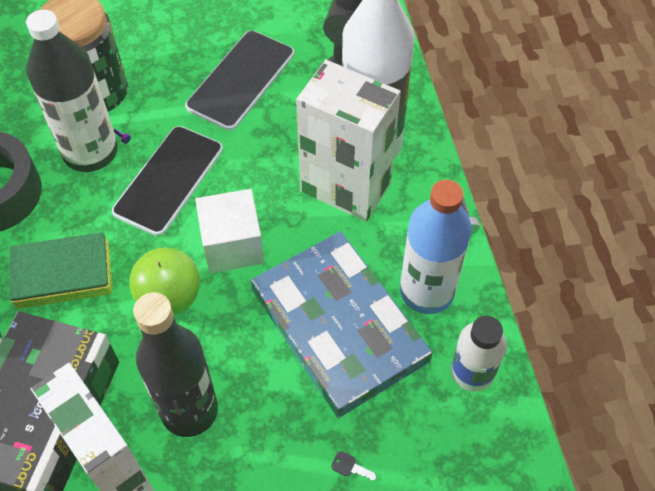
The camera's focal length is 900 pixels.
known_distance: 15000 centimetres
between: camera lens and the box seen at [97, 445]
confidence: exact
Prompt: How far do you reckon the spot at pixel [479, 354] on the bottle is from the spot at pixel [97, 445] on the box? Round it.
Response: 37 centimetres

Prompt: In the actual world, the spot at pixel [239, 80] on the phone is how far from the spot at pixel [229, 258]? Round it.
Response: 27 centimetres

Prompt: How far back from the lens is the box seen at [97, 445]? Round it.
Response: I think there's been a mix-up: it looks like 72 centimetres, not 15000 centimetres.

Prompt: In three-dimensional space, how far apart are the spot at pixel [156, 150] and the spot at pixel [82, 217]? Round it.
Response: 12 centimetres

